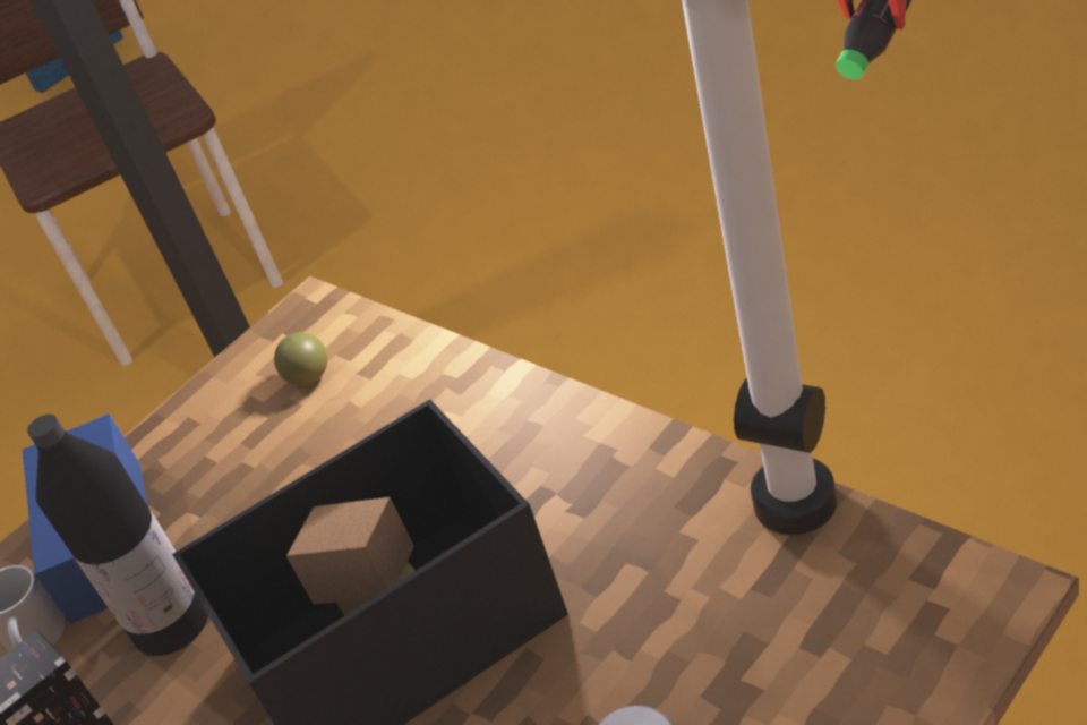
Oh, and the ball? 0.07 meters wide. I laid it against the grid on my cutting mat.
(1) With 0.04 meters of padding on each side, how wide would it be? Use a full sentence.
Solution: Going by the figure you gave, it's 0.15 meters.
